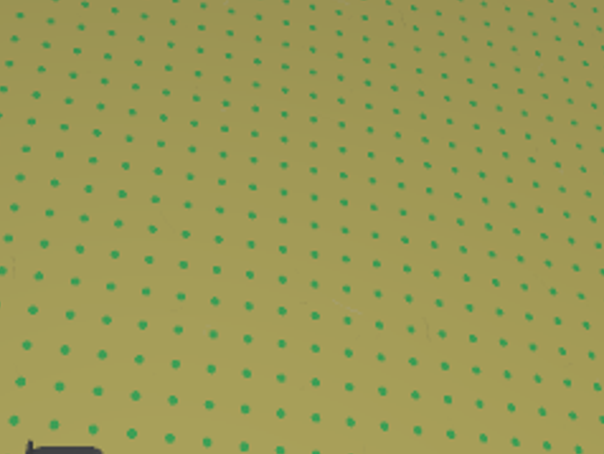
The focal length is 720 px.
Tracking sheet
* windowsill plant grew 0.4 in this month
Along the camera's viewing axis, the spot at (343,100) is 14.5 in out.
